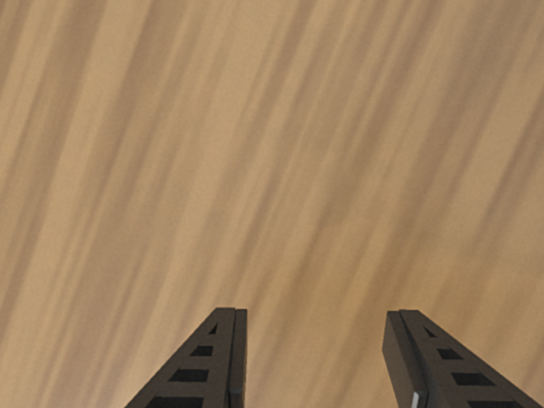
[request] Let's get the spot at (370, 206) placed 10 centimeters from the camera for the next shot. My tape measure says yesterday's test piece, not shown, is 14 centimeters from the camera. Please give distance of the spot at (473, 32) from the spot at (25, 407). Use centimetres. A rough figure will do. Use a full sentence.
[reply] Measured point to point, the spot at (473, 32) and the spot at (25, 407) are 15 centimeters apart.
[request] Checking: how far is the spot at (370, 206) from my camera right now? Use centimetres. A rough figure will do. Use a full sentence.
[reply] The spot at (370, 206) sits 12 centimeters from the camera.
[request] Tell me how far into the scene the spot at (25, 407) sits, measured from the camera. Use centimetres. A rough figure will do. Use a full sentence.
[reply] Along the camera's viewing axis, the spot at (25, 407) is 14 centimeters out.
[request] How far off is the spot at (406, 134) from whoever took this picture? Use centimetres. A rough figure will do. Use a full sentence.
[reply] The range from the camera to the spot at (406, 134) is 12 centimeters.
